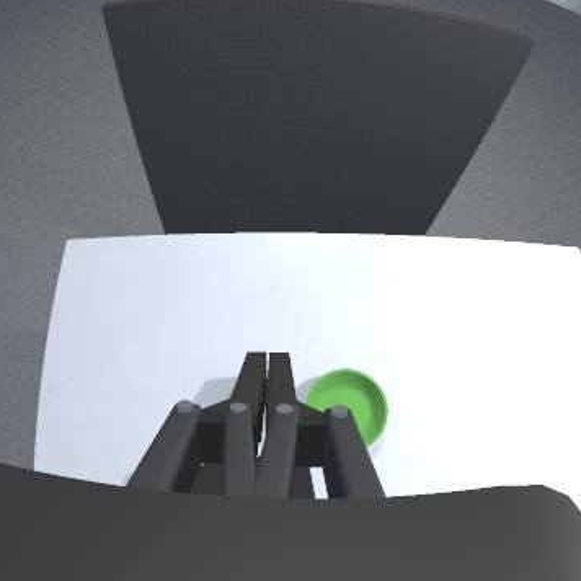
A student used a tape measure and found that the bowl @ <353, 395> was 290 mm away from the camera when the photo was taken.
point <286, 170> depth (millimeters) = 664
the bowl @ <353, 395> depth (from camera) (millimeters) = 290
